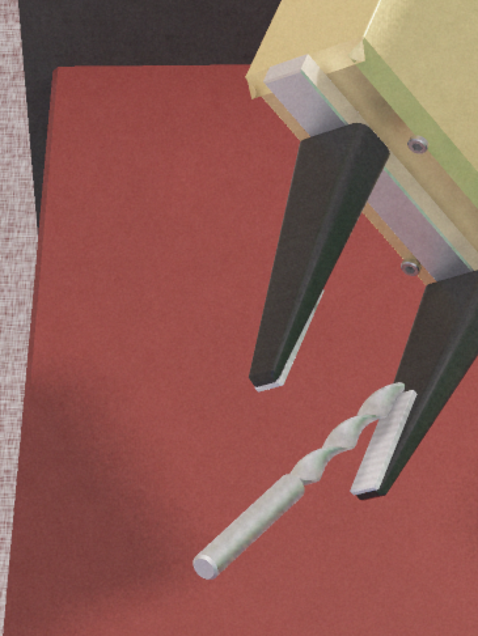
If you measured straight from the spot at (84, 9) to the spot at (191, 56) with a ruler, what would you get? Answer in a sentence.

They're about 41 mm apart.

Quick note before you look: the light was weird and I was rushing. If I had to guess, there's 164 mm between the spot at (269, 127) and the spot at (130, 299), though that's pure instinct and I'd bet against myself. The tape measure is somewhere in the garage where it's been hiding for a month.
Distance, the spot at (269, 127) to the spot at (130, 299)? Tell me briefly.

Estimated: 98 mm.

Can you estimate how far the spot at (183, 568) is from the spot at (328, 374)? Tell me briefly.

Around 96 mm.

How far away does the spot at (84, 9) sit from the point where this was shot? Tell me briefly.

Estimated at 1318 mm.

